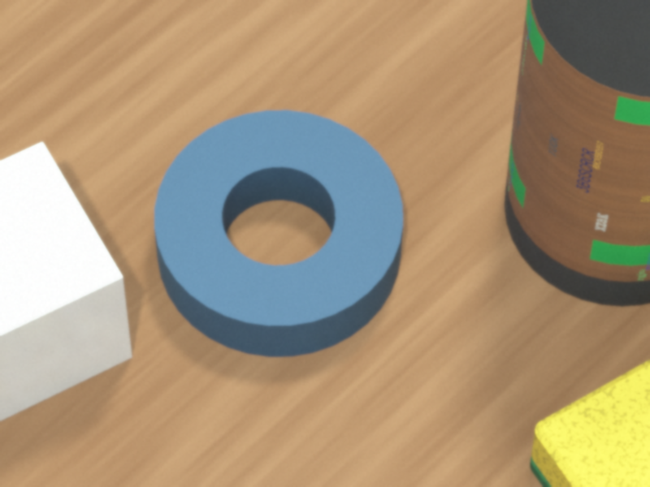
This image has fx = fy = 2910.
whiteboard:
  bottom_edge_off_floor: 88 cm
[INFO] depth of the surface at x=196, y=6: 88 cm
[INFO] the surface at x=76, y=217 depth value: 78 cm
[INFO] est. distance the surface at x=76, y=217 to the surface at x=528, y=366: 13 cm
